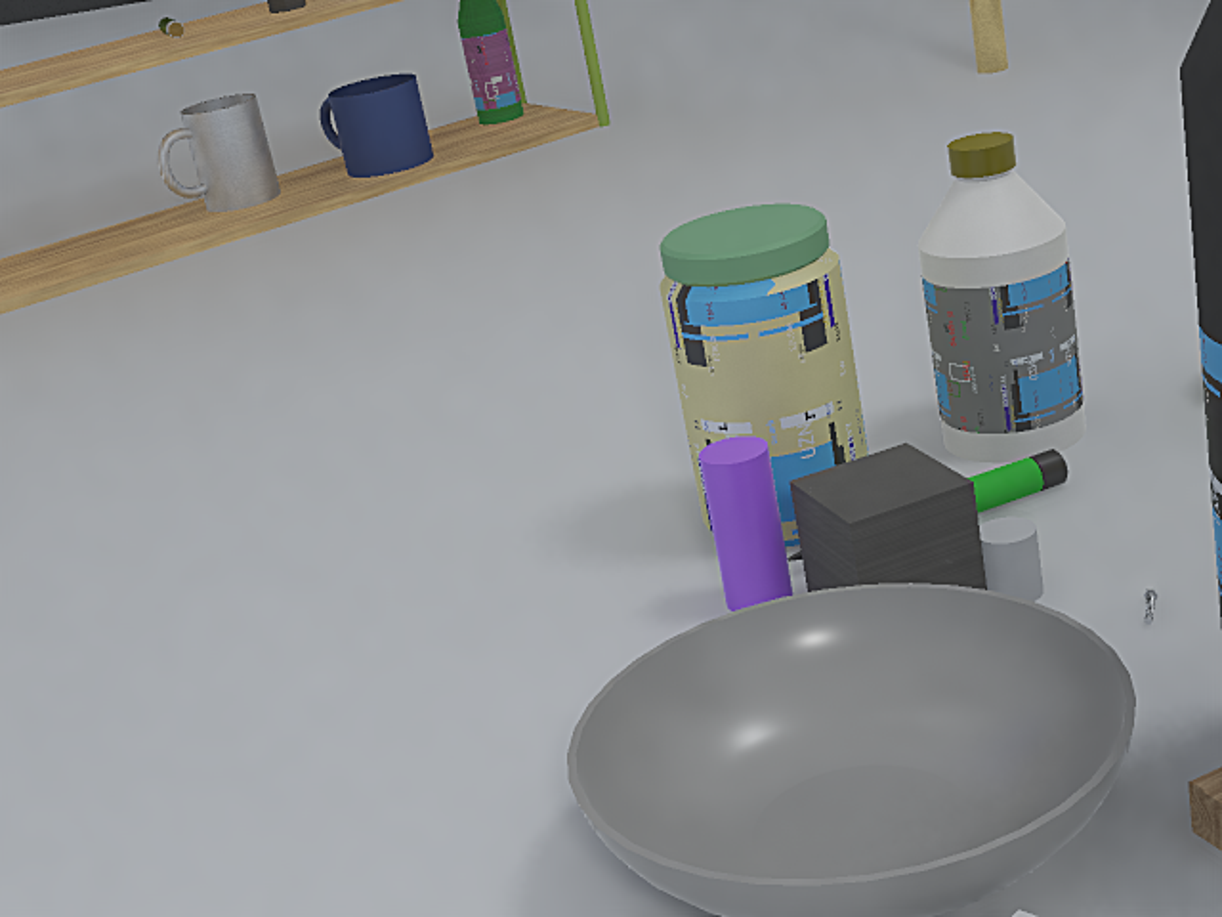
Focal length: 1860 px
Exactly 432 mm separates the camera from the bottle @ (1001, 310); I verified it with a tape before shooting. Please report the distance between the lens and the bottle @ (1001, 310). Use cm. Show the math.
Depth = 43.2 cm, as given
There's nothing to calculate: the depth is 43.2 cm.
